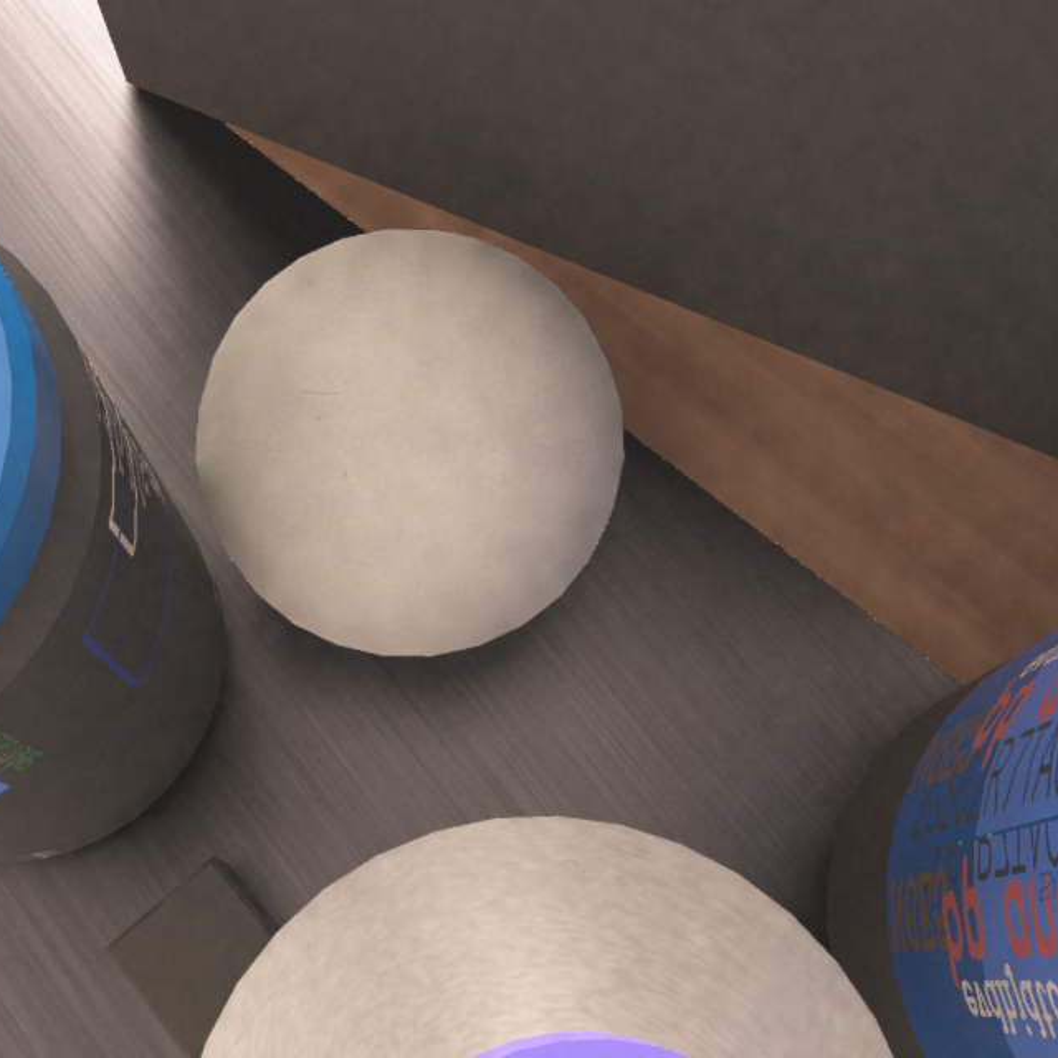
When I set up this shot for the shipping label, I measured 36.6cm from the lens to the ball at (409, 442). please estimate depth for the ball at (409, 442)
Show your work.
Depth ~ 36.6 cm (as stated)
So the depth is 36.6 cm.
